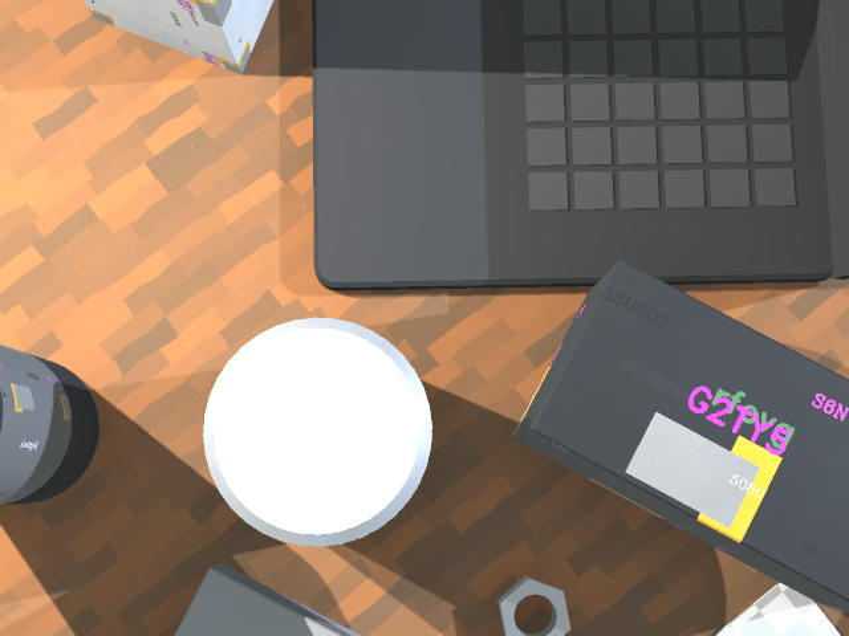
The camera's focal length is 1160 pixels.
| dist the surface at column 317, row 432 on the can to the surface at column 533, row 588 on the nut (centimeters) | 14 |
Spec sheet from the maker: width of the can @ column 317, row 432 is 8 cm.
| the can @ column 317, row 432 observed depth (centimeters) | 40 |
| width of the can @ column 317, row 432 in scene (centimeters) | 8 |
